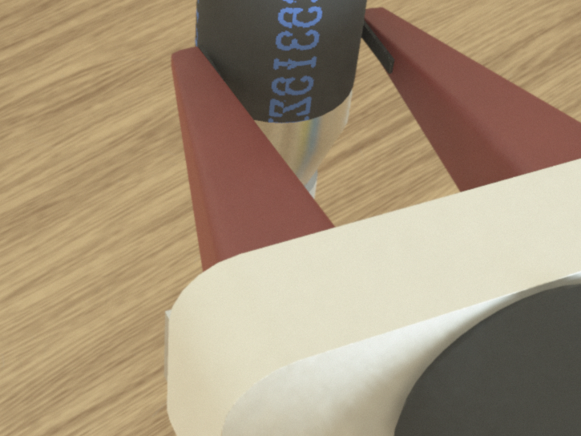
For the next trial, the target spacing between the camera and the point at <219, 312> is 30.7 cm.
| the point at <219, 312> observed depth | 22.5 cm. |
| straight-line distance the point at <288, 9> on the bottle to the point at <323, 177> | 47.6 cm. |
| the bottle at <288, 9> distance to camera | 29.2 cm. |
